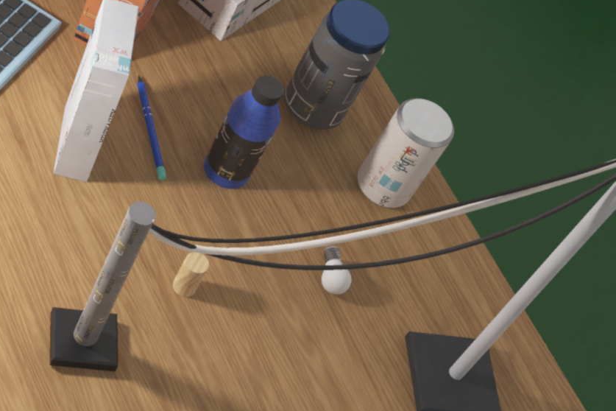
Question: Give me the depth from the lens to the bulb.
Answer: 1.45 m.

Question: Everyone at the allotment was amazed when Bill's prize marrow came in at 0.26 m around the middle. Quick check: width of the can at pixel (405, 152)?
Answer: 0.06 m.

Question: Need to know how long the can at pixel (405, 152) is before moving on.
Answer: 0.13 m.

